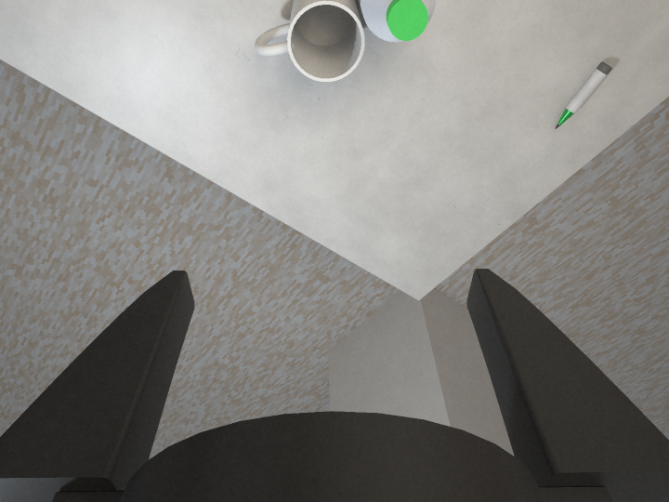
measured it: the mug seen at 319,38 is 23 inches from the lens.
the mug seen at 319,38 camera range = 23 inches
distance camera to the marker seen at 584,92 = 25 inches
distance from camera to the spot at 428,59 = 24 inches
